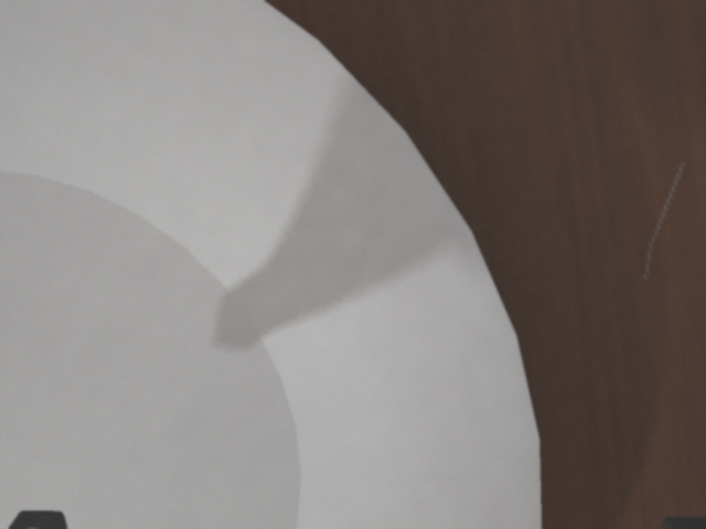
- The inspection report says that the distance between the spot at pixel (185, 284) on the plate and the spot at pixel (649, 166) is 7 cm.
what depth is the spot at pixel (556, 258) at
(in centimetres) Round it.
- Approximately 9 cm
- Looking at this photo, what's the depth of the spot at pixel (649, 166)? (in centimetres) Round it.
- Approximately 8 cm
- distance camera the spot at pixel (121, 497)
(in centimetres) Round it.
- Approximately 10 cm
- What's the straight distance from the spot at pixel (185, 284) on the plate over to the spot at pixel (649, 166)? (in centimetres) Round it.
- 7 cm
